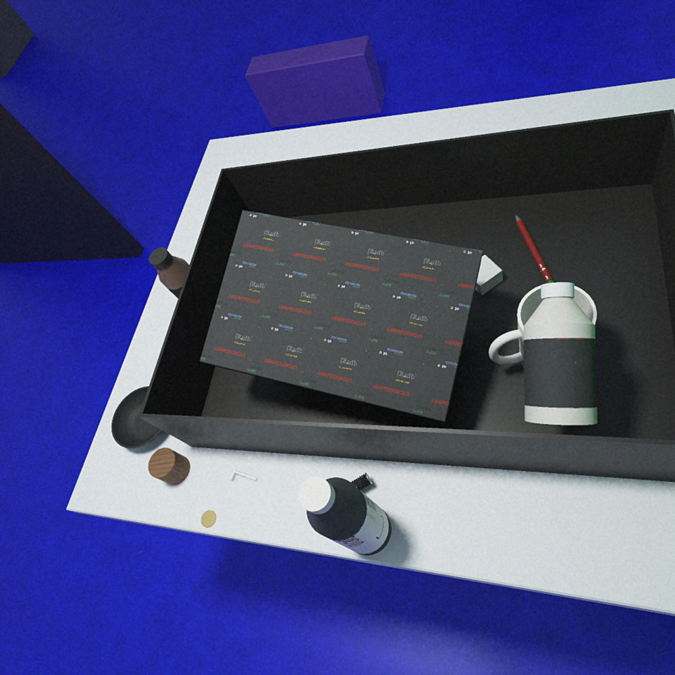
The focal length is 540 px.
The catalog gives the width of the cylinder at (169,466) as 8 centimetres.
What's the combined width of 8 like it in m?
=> 0.64m
